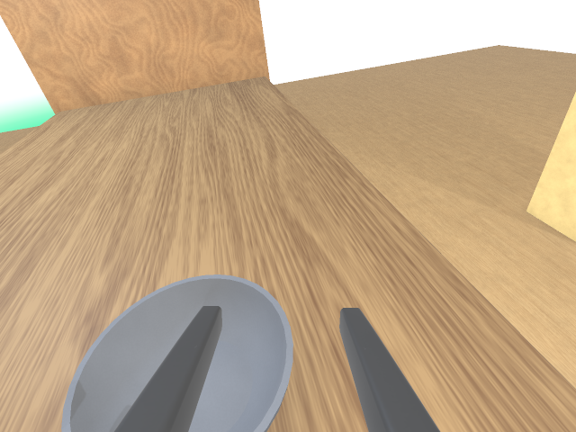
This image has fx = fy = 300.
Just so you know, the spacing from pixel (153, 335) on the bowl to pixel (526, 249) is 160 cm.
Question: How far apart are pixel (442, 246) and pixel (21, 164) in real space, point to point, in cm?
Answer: 147.2 cm.

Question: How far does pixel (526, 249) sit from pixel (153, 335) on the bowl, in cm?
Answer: 160 cm.

